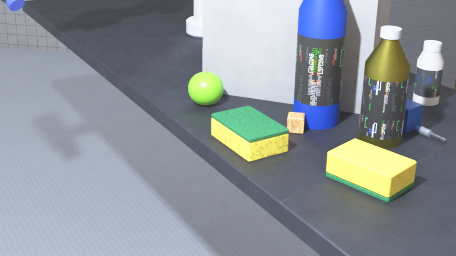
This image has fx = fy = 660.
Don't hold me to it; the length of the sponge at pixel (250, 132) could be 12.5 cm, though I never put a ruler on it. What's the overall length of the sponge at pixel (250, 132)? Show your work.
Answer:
Distance: about 98.1 cm
Edge pixels: (214, 113), (281, 152)
Span in the image = sqrt((281 - 214)^2 + (152 - 113)^2) = 78 px
Physical span = distance * span in the image / focal length = 98.1 * 78 / 660 = 11.6 cm
